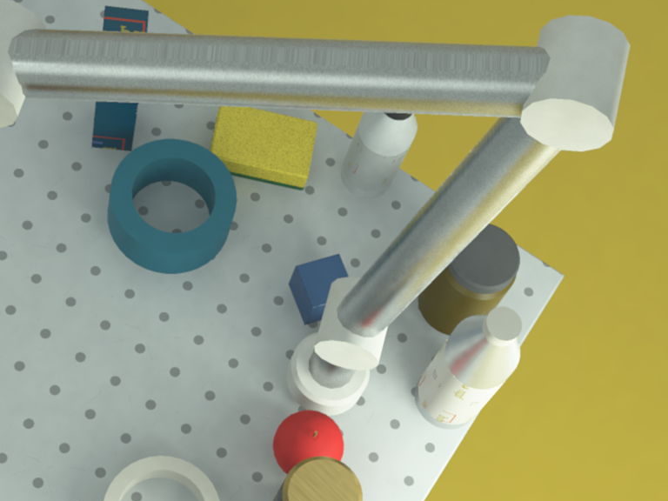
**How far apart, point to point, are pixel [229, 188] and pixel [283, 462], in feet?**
0.9

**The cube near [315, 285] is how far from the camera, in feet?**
4.7

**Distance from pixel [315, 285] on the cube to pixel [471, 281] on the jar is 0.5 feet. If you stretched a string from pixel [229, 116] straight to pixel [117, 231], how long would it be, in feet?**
0.6

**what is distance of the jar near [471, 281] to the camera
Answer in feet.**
4.7

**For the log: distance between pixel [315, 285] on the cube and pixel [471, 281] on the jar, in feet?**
0.5

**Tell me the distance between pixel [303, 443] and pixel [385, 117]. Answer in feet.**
1

